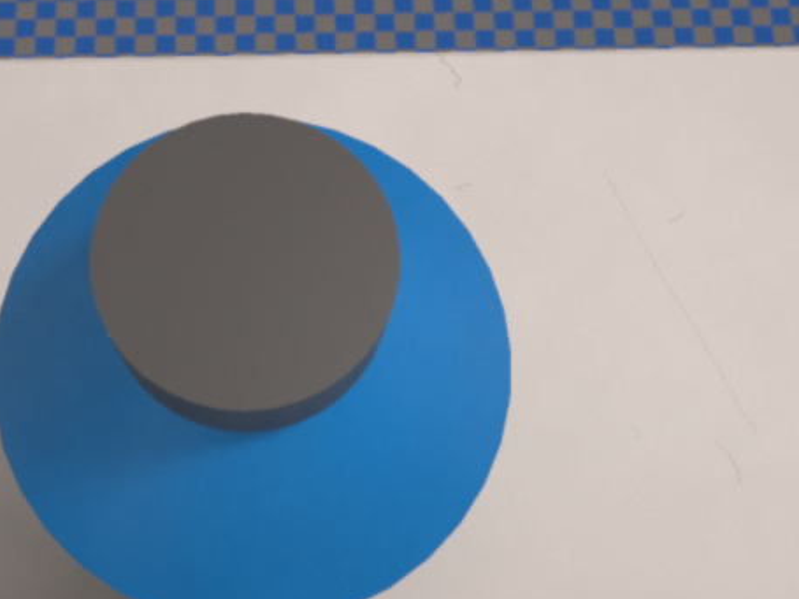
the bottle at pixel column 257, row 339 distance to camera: 12cm
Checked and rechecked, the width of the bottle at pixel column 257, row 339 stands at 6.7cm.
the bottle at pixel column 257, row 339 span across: 6.7cm
